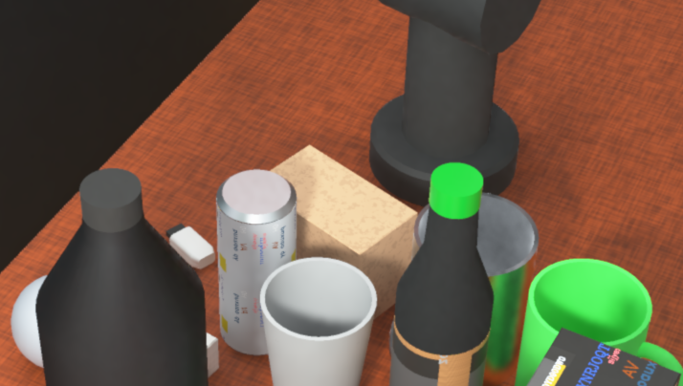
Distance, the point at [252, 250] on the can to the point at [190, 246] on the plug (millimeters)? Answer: 145
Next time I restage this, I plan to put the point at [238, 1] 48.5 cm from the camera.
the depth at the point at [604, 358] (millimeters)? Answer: 856
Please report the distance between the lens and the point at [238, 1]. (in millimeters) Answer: 1965
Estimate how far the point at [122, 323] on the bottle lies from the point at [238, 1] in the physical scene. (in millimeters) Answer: 1215
